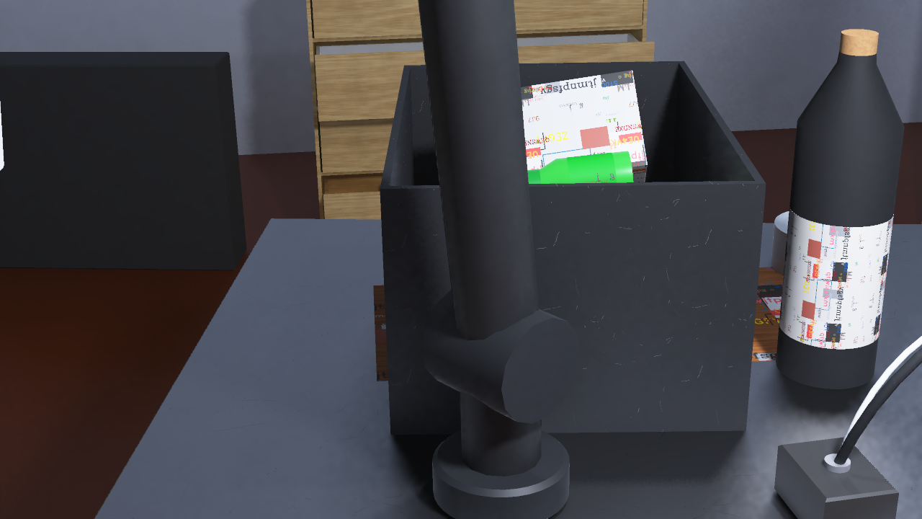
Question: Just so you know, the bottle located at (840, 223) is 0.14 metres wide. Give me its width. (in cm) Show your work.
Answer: Physical size = 14.0 cm (from the question)
There's nothing to calculate: the width is 14.0 cm.
